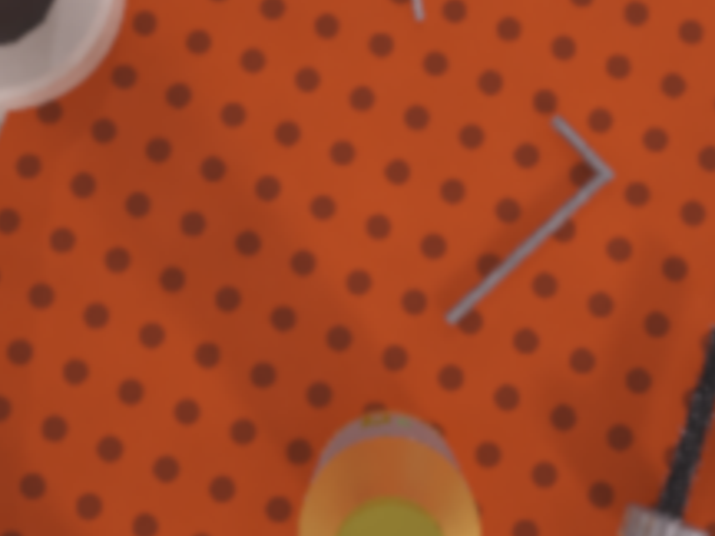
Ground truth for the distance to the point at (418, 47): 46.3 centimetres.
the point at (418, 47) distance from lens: 46.3 centimetres
